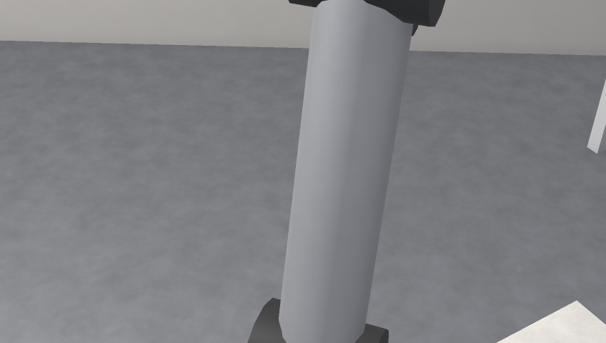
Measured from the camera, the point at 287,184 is 1.91 metres away.
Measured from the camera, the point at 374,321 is 1.57 metres away.
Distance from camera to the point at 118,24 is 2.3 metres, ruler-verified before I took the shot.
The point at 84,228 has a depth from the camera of 1.69 metres.
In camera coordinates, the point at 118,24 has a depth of 2.3 metres.
